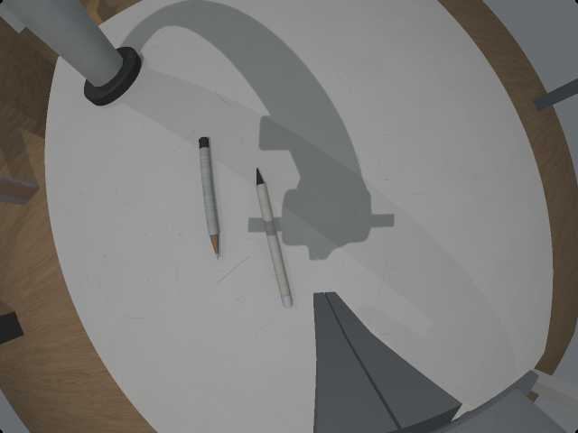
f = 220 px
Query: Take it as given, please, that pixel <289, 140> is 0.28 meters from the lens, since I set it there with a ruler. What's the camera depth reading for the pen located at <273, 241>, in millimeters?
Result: 258 mm
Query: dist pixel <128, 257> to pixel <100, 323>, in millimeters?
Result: 138 mm
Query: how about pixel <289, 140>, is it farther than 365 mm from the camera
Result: No
